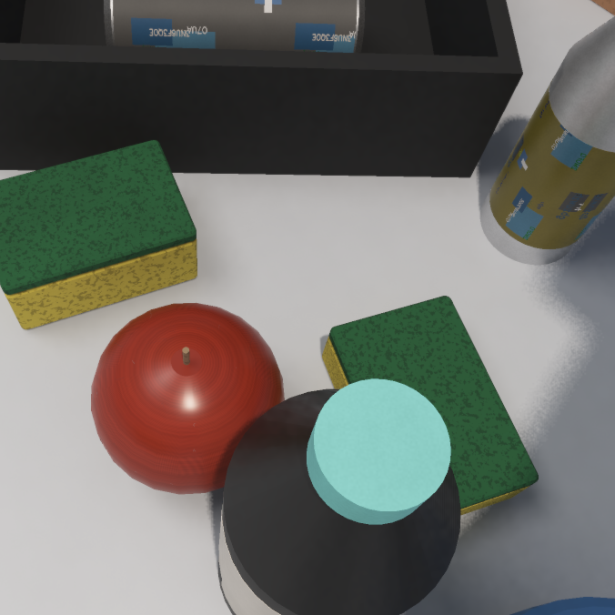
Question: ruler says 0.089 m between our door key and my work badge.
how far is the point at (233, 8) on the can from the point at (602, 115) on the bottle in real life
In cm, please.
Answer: around 18.9cm

